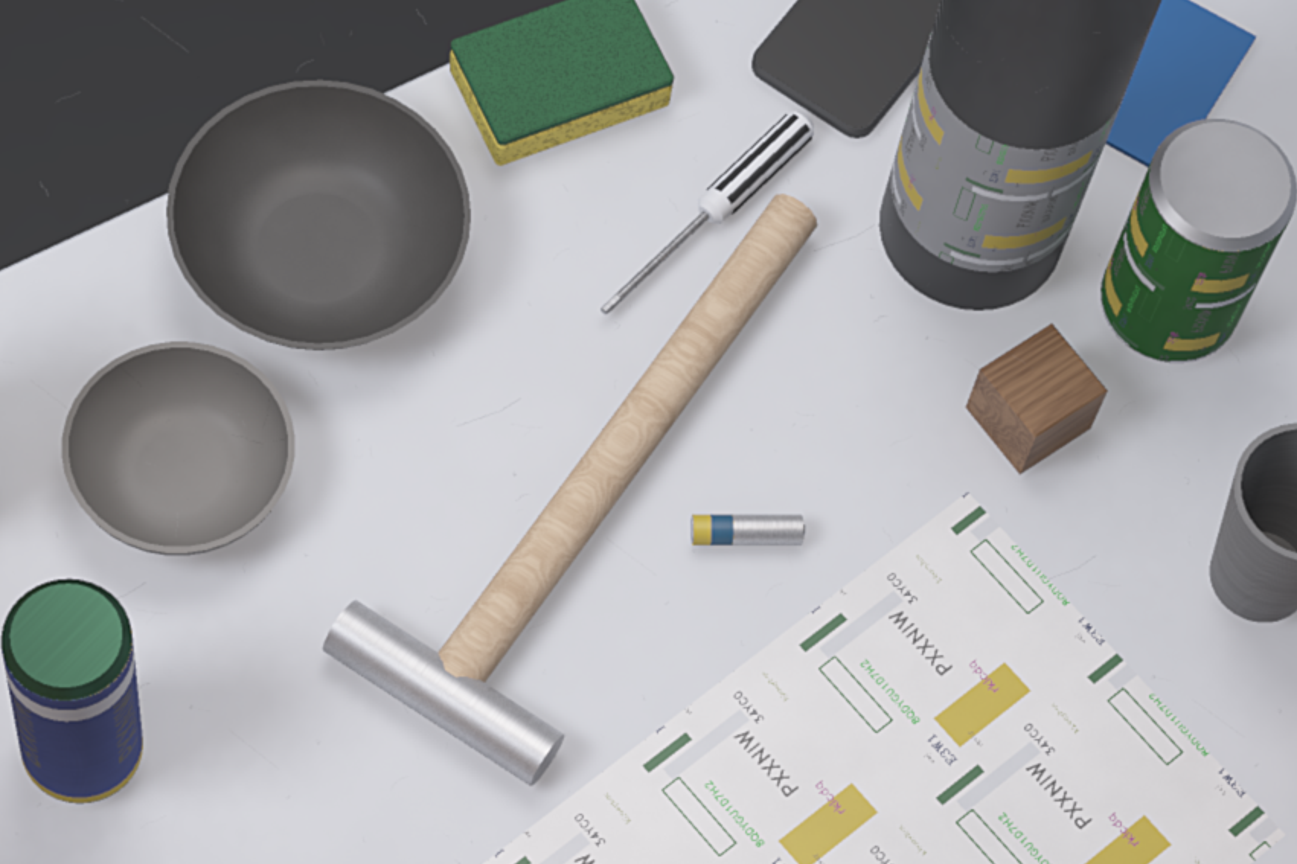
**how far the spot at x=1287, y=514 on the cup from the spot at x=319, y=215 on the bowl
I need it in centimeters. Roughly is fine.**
46 centimeters.

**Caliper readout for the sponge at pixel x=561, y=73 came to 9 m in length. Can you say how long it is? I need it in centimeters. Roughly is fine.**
9 m can't be right. It looks like about 9 centimeters.

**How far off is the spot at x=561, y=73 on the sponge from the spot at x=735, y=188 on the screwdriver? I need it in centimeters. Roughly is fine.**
10 centimeters.

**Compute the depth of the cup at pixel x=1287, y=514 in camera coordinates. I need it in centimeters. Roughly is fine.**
173 centimeters.

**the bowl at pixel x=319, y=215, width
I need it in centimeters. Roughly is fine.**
14 centimeters.

